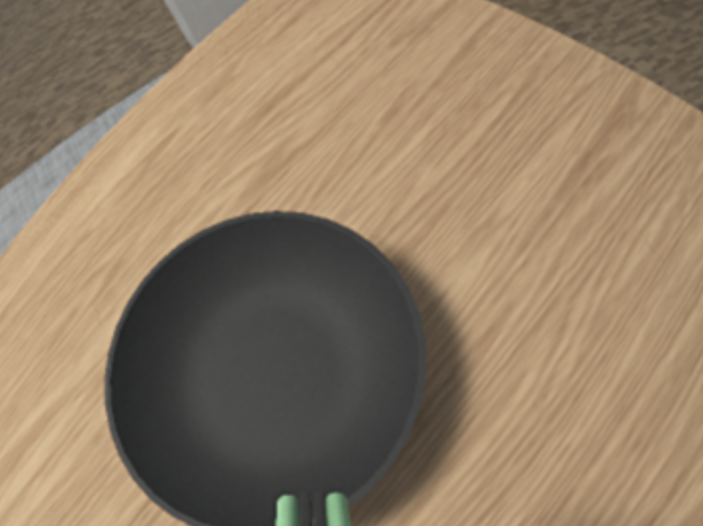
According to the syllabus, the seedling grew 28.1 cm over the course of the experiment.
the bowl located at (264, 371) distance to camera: 24.7 cm
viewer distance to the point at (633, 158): 26.6 cm
